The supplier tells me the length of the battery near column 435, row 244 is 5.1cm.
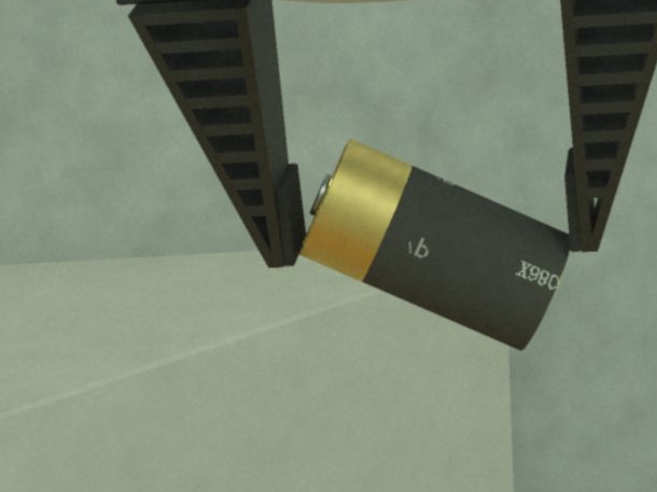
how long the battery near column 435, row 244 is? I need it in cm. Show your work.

Real size = 5.1 cm (given)
No estimate is needed, so the answer is 5.1 cm.
